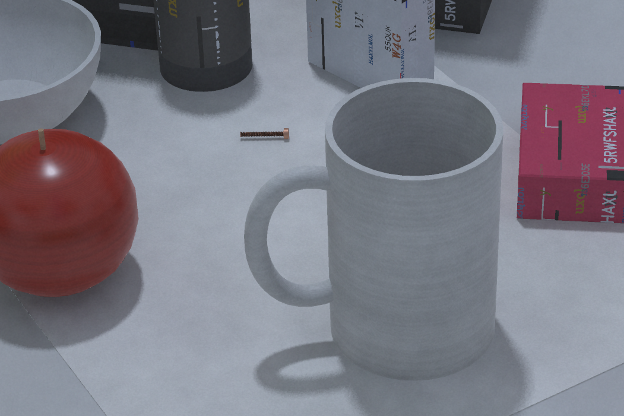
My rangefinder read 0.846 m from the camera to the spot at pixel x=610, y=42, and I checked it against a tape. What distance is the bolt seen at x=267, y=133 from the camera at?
~0.791 m

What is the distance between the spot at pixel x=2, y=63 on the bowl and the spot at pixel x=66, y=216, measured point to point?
~0.172 m

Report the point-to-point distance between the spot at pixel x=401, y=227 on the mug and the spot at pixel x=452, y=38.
~0.239 m

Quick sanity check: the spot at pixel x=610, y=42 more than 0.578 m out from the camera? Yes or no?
Yes

